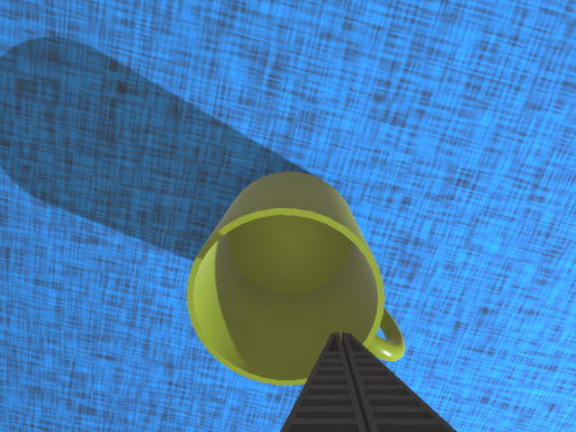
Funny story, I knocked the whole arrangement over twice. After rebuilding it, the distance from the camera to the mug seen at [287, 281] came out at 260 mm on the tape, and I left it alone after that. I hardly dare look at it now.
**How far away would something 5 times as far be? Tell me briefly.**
Going by the figure you gave, it's 1300 mm.

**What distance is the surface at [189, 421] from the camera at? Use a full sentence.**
Relative to the camera, the surface at [189, 421] sits at a depth of 302 mm.

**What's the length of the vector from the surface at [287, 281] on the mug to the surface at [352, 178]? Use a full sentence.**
The segment joining the surface at [287, 281] on the mug and the surface at [352, 178] has a length of 84 mm.

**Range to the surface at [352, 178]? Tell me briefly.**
The surface at [352, 178] sits 242 mm from the camera.

